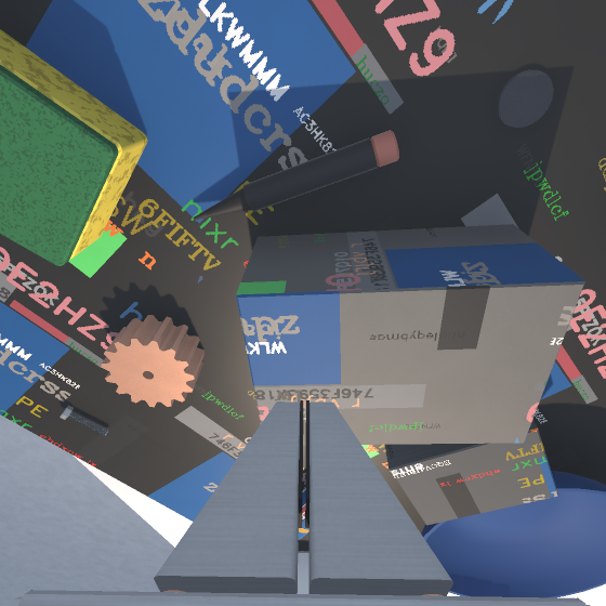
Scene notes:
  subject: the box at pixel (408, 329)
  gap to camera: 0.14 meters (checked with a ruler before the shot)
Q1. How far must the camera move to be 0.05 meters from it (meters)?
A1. It works out to 0.09 meters.

